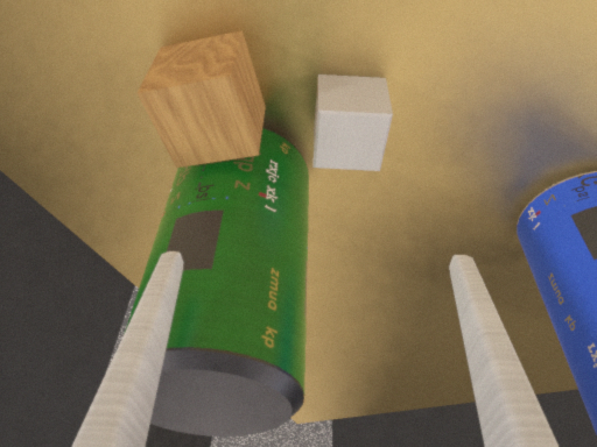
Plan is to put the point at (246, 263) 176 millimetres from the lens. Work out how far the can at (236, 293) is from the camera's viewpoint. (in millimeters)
148 millimetres.
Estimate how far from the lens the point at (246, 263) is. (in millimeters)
157 millimetres.
